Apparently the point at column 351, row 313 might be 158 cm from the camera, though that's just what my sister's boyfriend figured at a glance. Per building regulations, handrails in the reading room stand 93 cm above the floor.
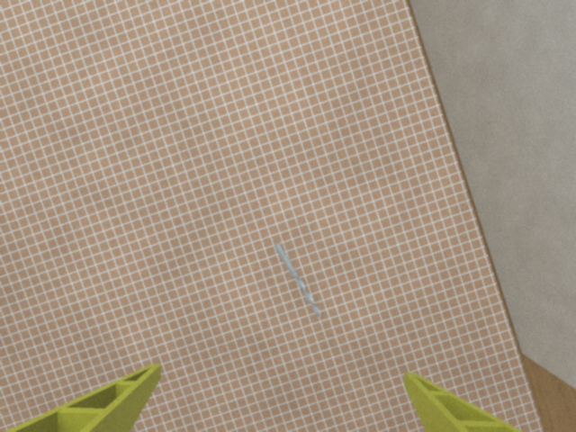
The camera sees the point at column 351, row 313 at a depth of 33 cm.
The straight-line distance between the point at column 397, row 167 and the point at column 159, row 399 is 31 cm.
